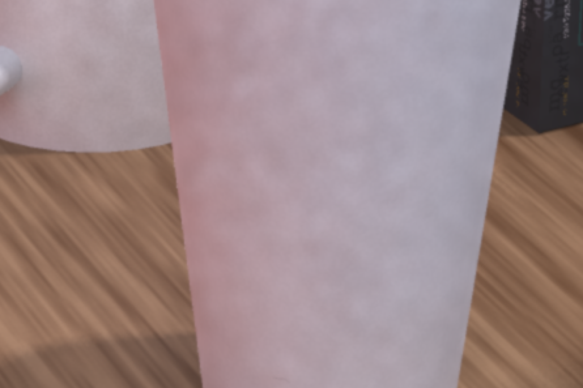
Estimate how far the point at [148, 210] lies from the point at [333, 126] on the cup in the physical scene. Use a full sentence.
The Euclidean distance from the point at [333, 126] on the cup to the point at [148, 210] measures 140 mm.
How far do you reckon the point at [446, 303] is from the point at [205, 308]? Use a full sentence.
The distance from the point at [446, 303] to the point at [205, 308] is 47 mm.
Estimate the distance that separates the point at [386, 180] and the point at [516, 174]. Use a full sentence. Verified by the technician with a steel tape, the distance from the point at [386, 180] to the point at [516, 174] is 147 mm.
The vector from the point at [386, 180] to the point at [516, 174] has a length of 147 mm.
